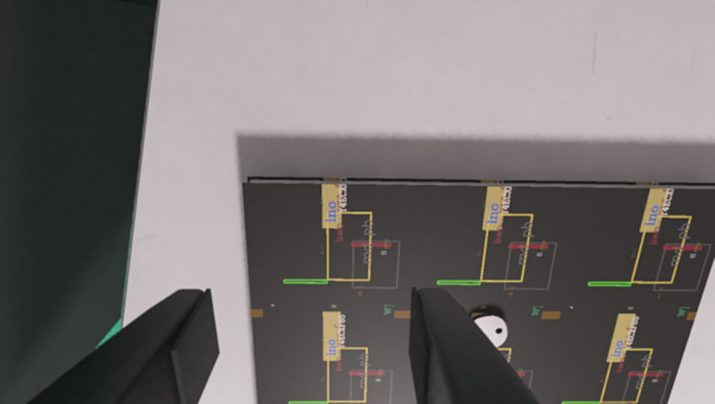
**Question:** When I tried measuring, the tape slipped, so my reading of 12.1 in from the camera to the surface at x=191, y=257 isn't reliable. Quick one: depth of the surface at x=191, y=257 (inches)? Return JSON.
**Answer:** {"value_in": 9.2}

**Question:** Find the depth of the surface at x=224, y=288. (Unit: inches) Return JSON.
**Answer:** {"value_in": 9.4}

